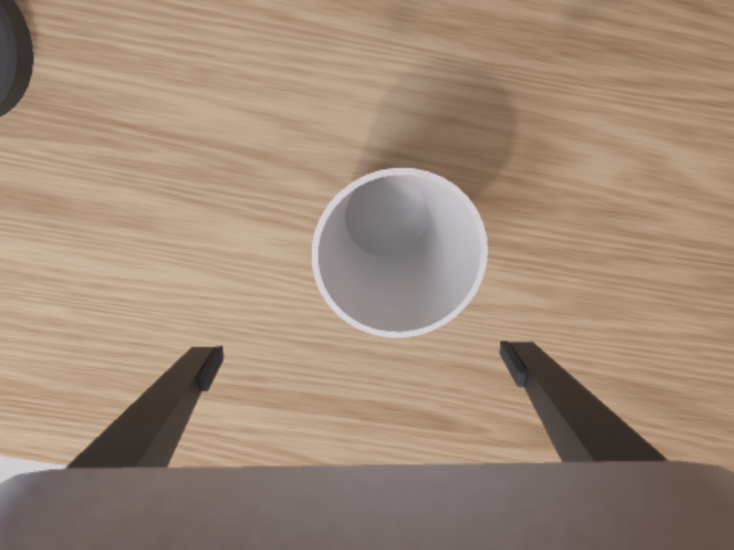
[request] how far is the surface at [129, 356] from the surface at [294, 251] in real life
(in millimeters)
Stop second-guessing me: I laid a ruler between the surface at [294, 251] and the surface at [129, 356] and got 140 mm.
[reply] 140 millimeters.
